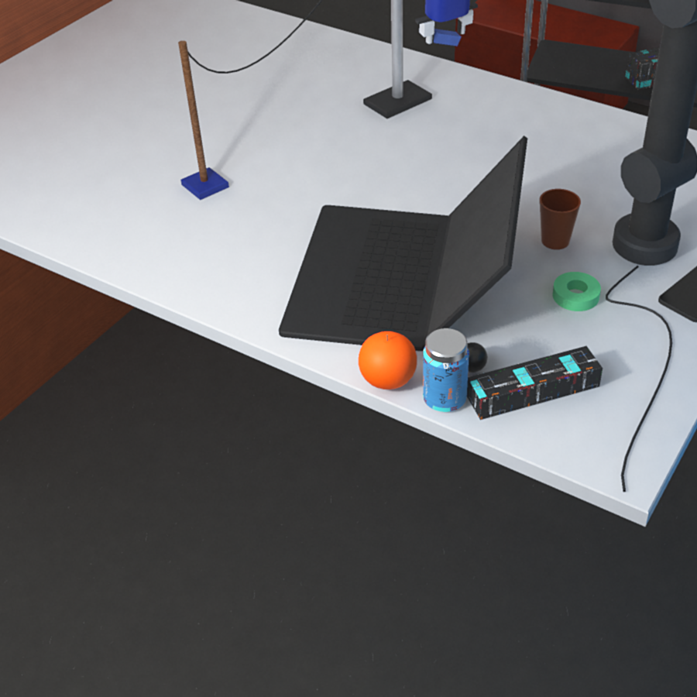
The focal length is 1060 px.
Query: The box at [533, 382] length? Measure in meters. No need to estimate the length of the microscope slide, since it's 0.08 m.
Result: 0.19 m
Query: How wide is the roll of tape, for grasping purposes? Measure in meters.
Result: 0.07 m
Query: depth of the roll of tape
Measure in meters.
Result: 1.6 m
